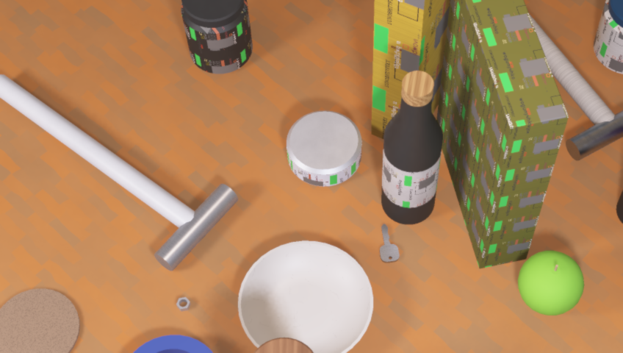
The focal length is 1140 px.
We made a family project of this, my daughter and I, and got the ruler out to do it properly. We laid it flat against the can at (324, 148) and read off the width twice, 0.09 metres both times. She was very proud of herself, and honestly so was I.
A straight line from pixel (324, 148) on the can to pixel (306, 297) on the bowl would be 0.19 metres long.
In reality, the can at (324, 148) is 0.09 metres wide.
